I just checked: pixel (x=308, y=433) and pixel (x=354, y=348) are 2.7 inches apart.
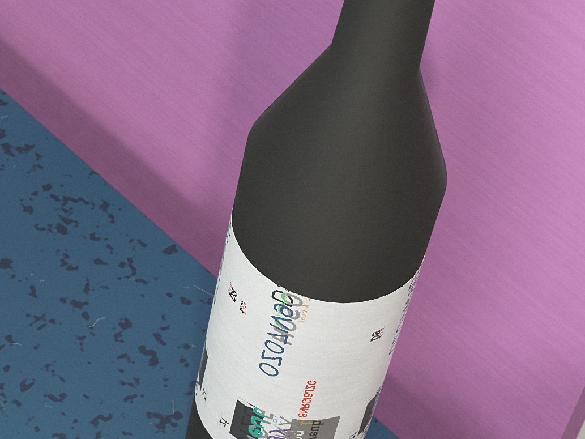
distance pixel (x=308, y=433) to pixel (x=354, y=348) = 2.7 inches
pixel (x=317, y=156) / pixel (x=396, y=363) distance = 14.7 inches
